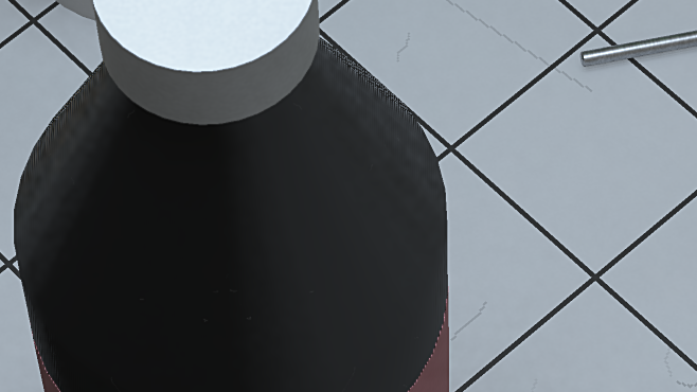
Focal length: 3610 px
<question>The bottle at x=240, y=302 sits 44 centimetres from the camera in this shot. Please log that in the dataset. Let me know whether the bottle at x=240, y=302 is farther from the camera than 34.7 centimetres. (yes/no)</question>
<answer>yes</answer>
